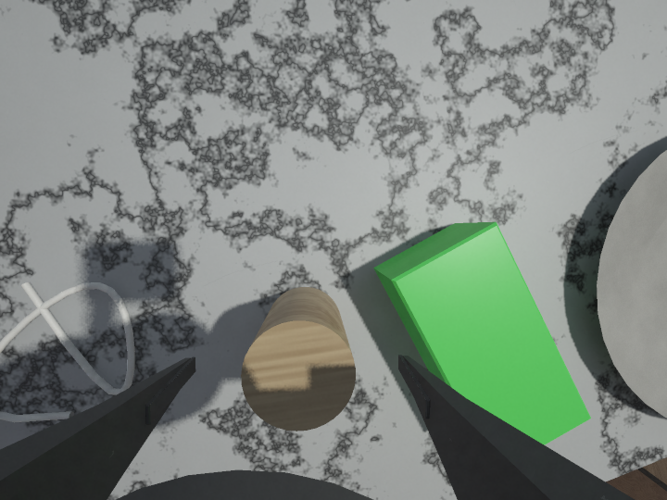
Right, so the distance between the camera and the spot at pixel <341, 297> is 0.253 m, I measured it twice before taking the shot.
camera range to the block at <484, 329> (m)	0.198
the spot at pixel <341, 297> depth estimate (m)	0.253
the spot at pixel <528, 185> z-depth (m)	0.256
